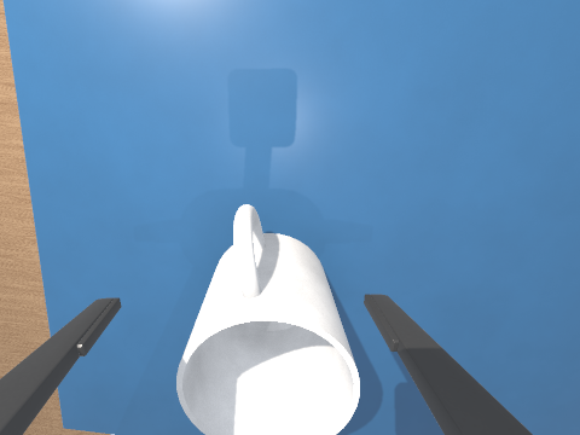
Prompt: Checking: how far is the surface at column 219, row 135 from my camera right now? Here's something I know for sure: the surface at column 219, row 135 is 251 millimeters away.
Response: I'll go with the given 251 millimeters.

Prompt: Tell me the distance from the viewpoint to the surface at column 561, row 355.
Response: That's 349 millimeters.

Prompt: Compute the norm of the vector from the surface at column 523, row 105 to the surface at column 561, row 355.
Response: It comes to 275 millimeters.

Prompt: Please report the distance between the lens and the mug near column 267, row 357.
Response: It's 278 millimeters away.

